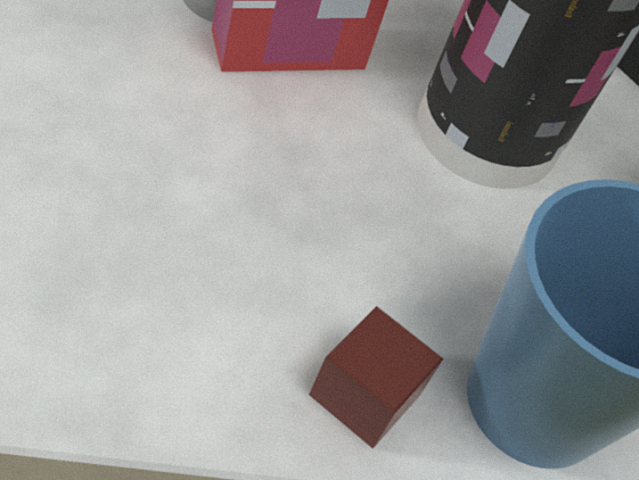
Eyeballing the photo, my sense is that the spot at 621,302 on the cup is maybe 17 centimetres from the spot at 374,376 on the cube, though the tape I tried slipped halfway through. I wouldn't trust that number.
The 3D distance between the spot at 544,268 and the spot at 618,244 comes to 2.6 centimetres.
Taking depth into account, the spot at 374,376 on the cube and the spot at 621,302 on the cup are 9.7 centimetres apart.
